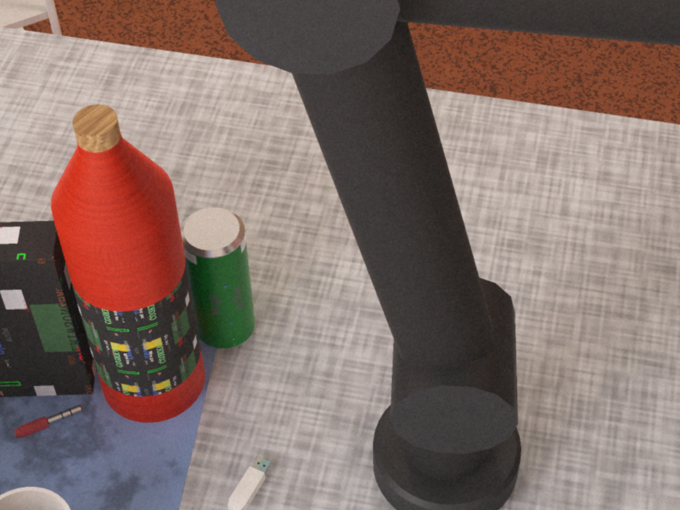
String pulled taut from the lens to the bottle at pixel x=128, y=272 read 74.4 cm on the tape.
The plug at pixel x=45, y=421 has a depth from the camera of 85.9 cm.
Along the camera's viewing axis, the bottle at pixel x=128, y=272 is 74.4 cm out.
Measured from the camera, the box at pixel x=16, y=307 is 80.4 cm away.
